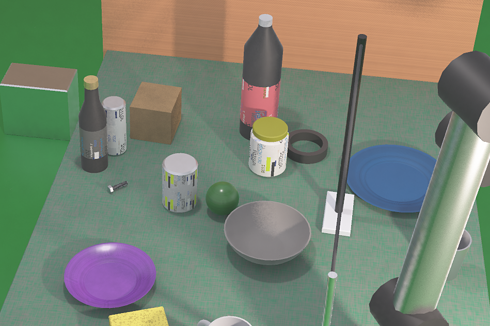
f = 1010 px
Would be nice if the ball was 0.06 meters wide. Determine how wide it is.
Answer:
0.07 meters
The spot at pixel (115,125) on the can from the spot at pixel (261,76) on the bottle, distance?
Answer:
0.34 meters
